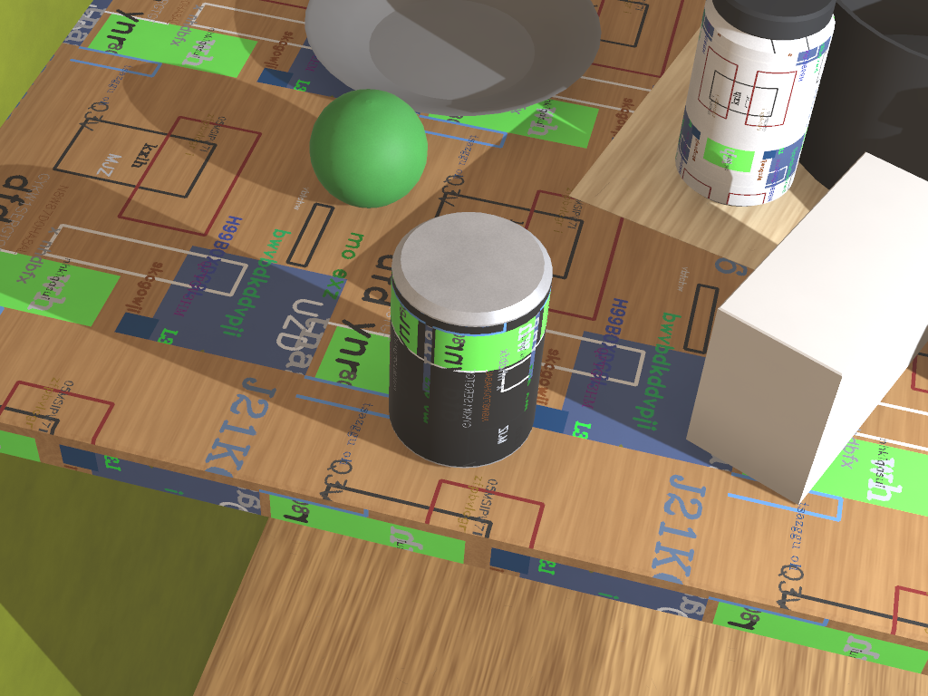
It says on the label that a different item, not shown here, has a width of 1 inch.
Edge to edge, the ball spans 2.5 inches.
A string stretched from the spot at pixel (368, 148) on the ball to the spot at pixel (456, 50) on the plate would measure 6.9 inches.
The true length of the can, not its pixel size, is 5 inches.
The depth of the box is 28 inches.
